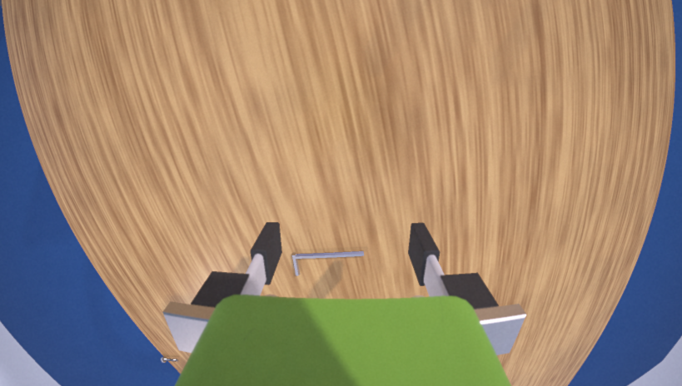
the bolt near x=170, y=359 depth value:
10 in
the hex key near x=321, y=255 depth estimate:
8 in
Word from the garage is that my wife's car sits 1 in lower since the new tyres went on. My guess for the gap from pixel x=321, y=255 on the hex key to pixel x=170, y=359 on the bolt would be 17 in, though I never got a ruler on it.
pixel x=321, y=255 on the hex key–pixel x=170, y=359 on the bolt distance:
9 in
